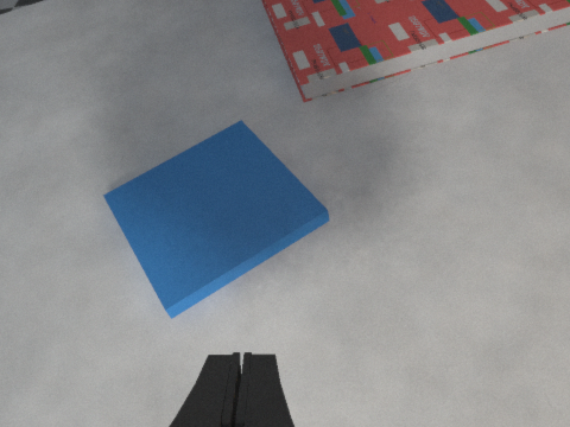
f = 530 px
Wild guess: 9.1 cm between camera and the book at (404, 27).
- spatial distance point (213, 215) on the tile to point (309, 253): 5.7 cm.
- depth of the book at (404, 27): 35 cm.
